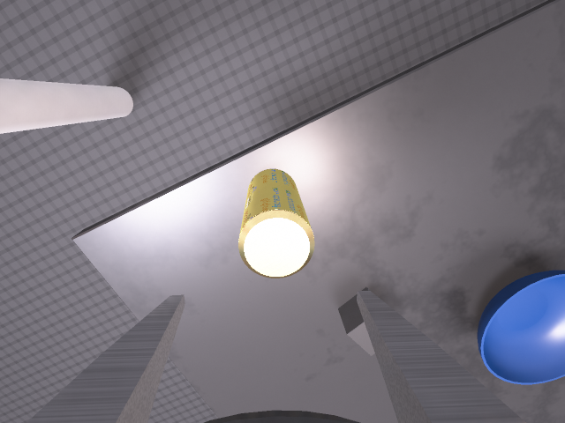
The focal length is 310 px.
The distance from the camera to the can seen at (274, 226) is 202 millimetres.
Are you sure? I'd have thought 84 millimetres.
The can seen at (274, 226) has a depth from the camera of 202 millimetres.
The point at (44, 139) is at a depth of 989 millimetres.
